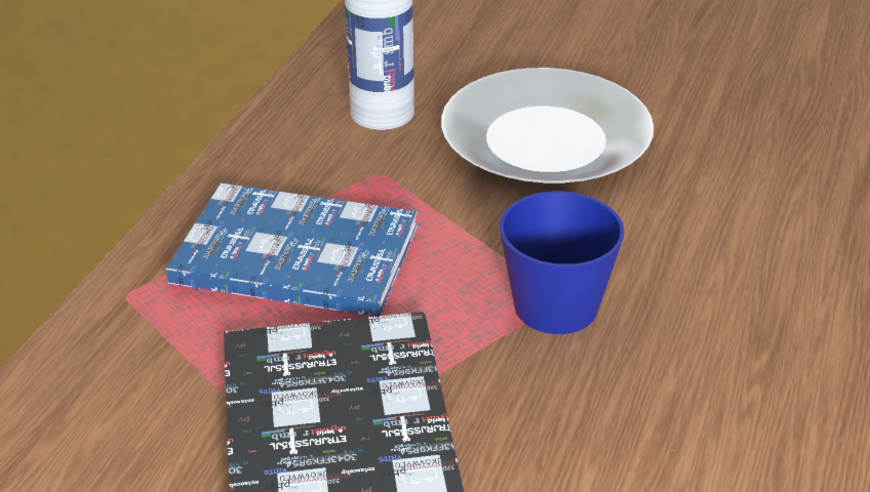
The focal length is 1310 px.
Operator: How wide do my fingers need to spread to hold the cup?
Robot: The true width of the cup is 8.2 cm.
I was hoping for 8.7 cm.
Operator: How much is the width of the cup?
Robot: The cup has a width of 8.2 cm.
